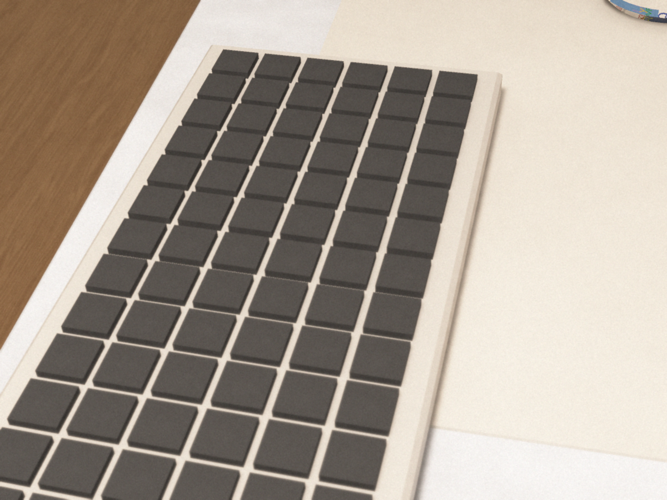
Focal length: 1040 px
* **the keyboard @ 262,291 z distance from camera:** 341 mm.
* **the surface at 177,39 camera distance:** 1884 mm.
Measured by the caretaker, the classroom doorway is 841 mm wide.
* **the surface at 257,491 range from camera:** 284 mm.
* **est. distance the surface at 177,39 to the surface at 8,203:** 496 mm.
